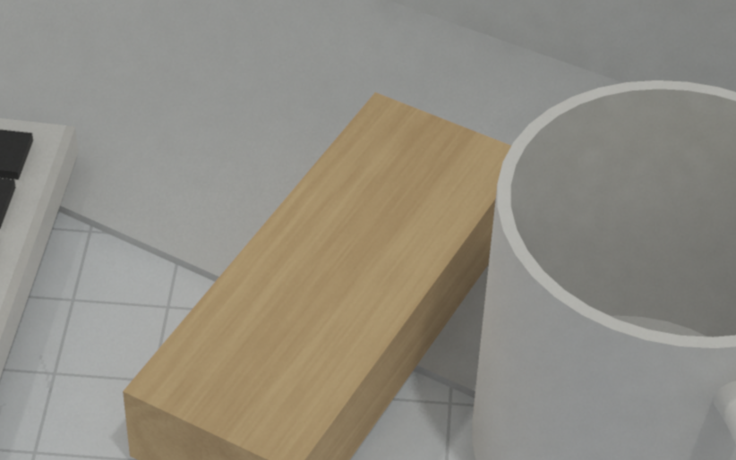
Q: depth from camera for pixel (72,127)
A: ~53.4 cm
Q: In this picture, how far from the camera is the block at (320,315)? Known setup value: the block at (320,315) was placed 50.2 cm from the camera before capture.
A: 50.2 cm
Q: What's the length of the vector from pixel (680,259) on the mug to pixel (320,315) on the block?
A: ~10.1 cm
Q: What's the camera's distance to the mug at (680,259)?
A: ~51.6 cm
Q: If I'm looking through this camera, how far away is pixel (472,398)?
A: ~52.3 cm
